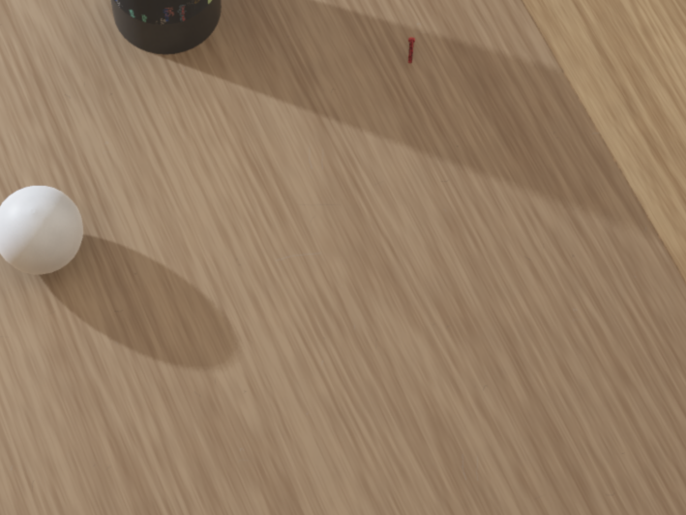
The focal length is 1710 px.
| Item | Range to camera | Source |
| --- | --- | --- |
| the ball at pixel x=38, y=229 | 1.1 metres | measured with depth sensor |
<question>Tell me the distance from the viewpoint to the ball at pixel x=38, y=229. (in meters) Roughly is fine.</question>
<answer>1.1 metres</answer>
